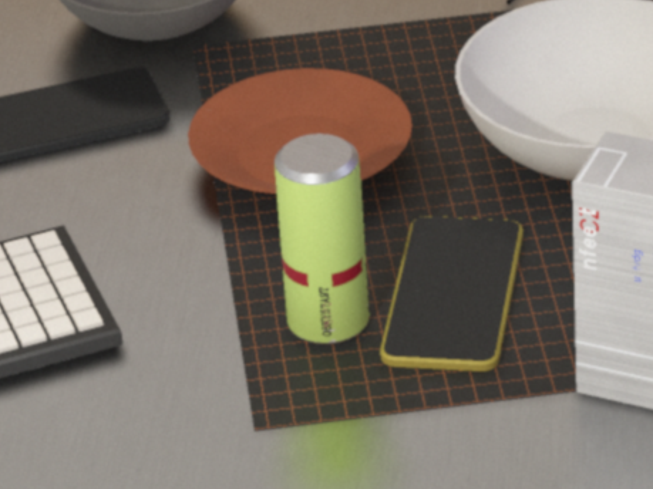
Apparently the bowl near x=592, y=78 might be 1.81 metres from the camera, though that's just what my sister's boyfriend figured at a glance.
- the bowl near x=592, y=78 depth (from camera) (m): 2.31
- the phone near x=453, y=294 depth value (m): 2.12
